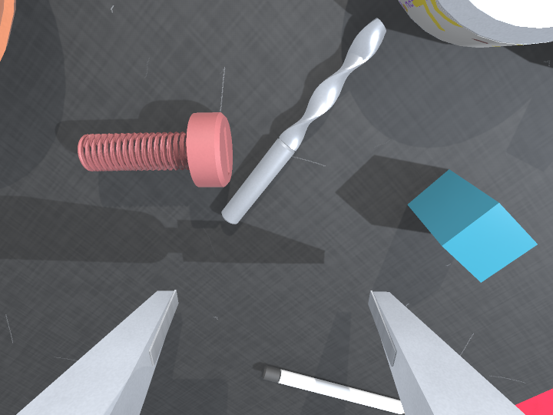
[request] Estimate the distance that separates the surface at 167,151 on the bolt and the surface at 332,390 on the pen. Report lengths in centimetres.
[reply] about 18.1 centimeters
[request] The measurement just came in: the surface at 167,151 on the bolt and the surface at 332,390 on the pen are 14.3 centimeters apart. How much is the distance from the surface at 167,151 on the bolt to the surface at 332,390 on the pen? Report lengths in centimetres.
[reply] 14.3 centimeters
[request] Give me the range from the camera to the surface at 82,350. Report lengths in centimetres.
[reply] about 16.3 centimeters
